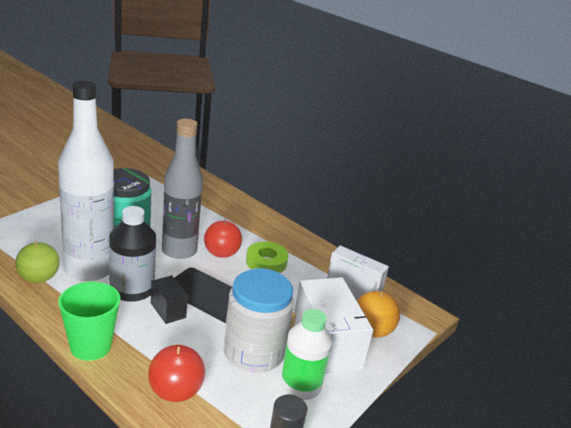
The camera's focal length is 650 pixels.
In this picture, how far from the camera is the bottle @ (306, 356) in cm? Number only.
80.2
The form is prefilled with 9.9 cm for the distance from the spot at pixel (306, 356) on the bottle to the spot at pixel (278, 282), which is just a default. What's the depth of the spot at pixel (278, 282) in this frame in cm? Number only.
85.2
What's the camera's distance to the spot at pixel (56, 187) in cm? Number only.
121.4
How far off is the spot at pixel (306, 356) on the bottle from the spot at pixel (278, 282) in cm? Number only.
10.6
